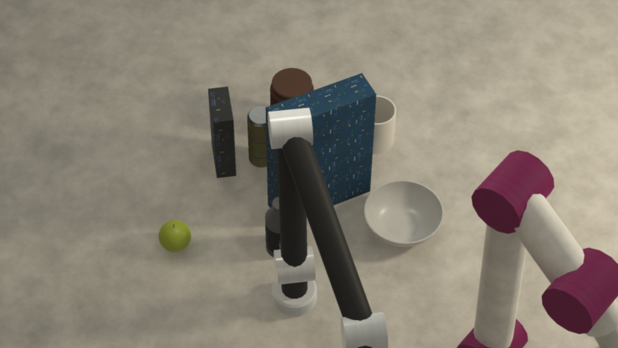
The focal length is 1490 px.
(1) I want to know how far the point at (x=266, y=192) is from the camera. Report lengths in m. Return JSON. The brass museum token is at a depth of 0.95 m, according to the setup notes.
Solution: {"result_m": 2.94}
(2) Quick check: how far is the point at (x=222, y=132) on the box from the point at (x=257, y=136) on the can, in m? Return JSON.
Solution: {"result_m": 0.08}
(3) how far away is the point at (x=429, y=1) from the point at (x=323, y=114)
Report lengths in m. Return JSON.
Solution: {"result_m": 0.69}
